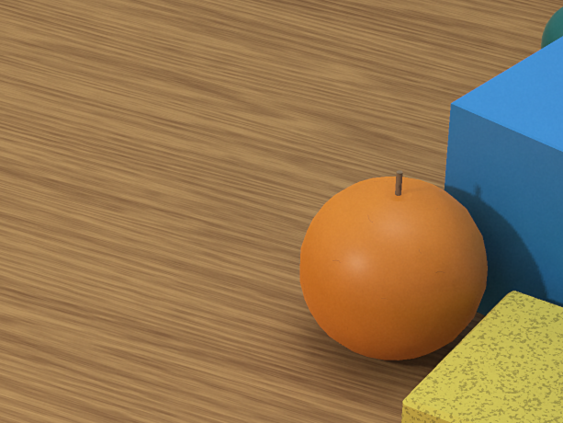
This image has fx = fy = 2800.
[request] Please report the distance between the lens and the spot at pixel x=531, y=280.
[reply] Roughly 112.1 cm.
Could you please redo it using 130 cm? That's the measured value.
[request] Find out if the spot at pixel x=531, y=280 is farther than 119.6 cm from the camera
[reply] Yes.
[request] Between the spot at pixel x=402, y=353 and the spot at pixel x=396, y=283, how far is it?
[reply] Roughly 4 cm.
